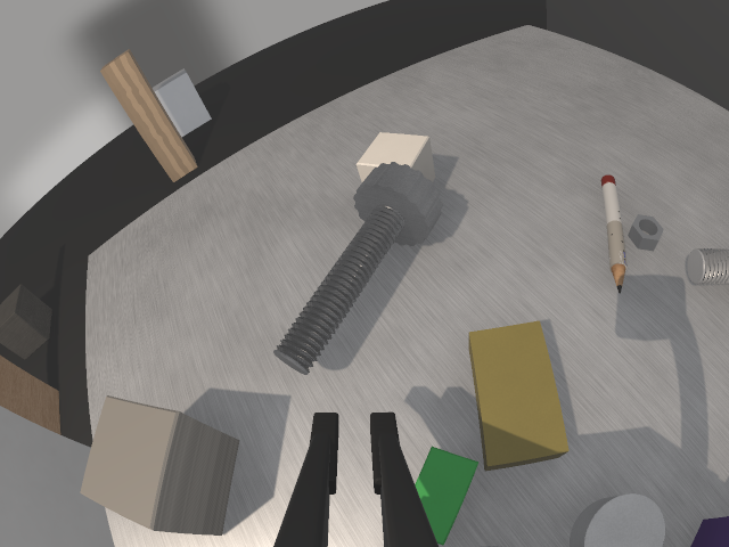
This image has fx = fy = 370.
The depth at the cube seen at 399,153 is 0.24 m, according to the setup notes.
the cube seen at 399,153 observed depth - 0.24 m
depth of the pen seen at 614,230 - 0.2 m
